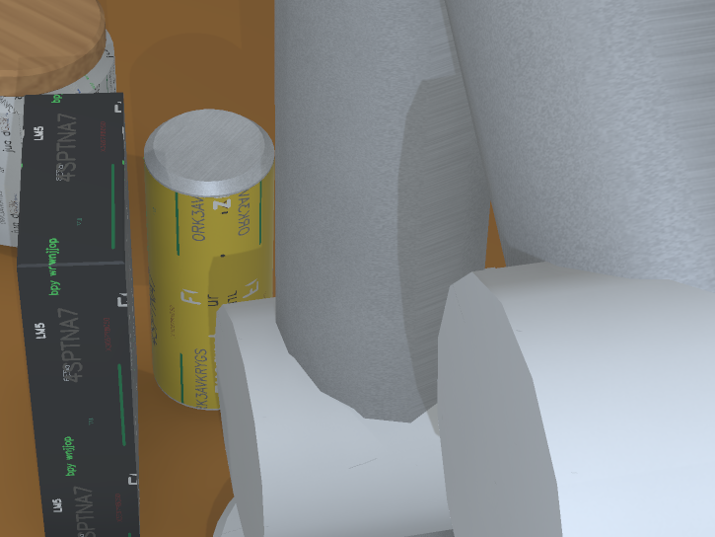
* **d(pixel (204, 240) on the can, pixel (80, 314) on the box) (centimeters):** 8.8
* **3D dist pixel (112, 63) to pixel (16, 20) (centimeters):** 4.8
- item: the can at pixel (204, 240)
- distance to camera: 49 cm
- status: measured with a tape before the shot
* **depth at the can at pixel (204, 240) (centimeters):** 49
